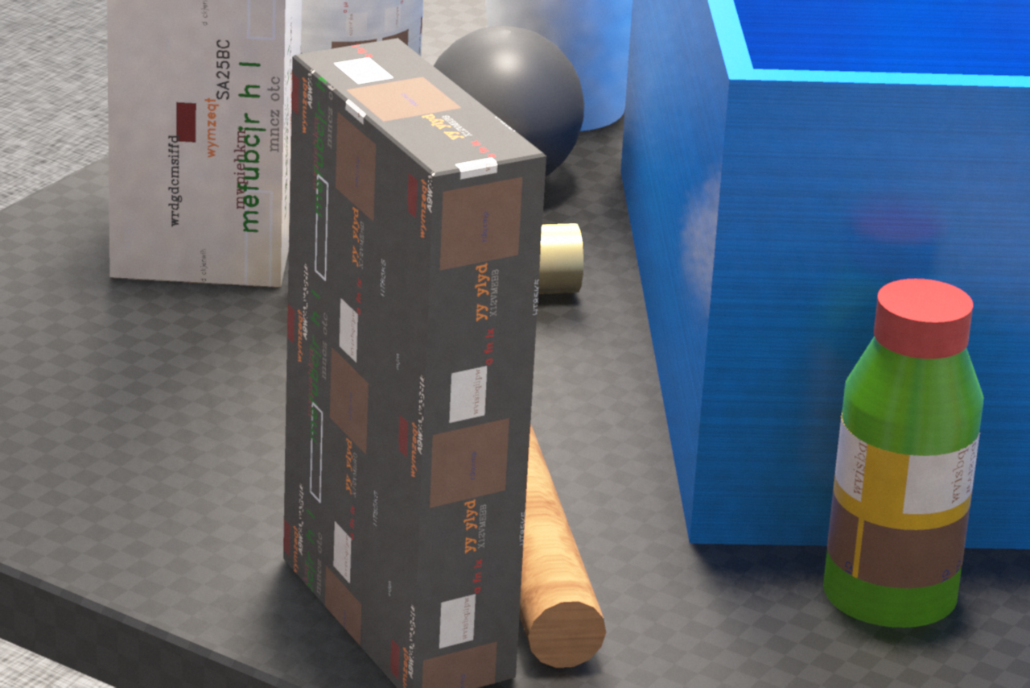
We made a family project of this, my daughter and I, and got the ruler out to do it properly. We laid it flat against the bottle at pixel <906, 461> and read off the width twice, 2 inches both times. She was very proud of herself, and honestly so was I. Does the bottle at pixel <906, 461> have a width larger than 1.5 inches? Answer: Yes
